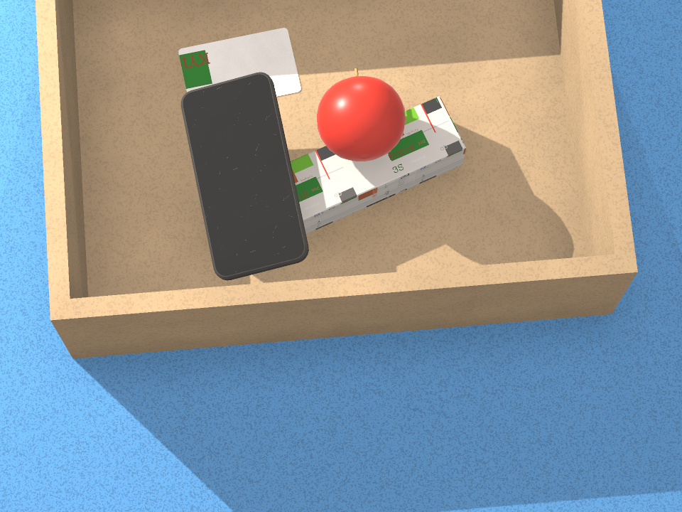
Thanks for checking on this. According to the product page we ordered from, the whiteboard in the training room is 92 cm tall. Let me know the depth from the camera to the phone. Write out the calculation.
Physical size ≈ 14.6 cm
Opposite edges: (223, 82), (264, 271)
Apparent size = √((264 - 223)² + (271 - 82)²) = 193 px
Focal length ≈ 1880 px
Depth = focal length · physical size / apparent size = 1880 · 14.6 / 193 = 142.2 cm
